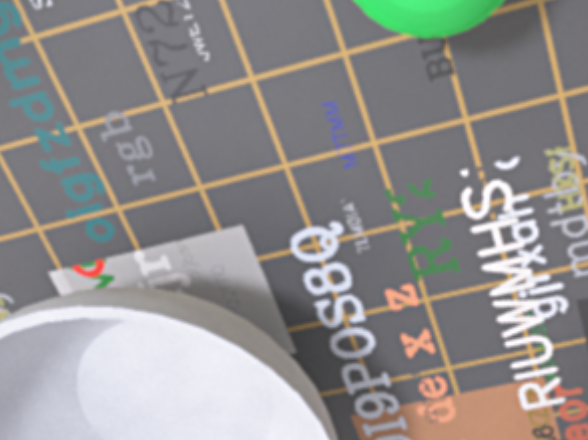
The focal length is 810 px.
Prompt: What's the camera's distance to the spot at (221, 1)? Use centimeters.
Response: About 19.8 centimeters from the camera.

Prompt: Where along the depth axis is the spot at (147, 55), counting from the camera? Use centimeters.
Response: 20.8 centimeters from the camera.

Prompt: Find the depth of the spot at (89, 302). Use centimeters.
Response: About 20 centimeters from the camera.

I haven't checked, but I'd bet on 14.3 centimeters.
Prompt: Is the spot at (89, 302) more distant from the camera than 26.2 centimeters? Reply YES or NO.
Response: NO.

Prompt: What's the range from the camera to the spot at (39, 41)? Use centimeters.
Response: Somewhere near 21.2 centimeters.

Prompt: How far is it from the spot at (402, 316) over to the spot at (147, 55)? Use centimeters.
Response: Roughly 9.8 centimeters.

